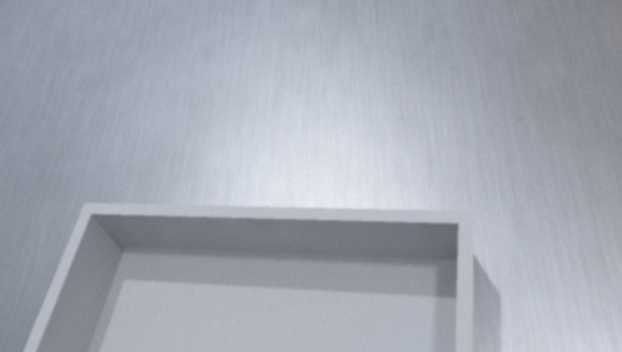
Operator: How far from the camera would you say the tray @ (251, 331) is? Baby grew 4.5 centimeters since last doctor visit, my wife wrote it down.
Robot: ~20.6 centimeters
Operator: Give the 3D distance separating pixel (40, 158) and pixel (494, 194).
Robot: ~20.4 centimeters
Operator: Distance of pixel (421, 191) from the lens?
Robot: ~22.5 centimeters
